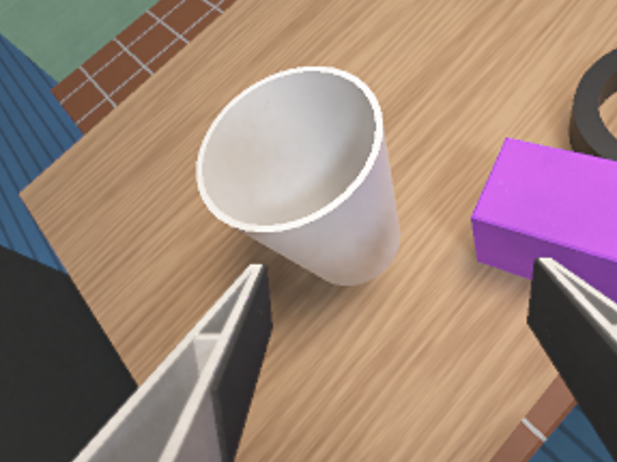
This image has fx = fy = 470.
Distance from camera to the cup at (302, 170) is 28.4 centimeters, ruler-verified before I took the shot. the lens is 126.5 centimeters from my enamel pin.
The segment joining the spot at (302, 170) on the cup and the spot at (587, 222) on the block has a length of 15.9 centimeters.
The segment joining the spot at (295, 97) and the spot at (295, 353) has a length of 14.7 centimeters.
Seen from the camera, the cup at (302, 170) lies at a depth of 28.4 centimeters.
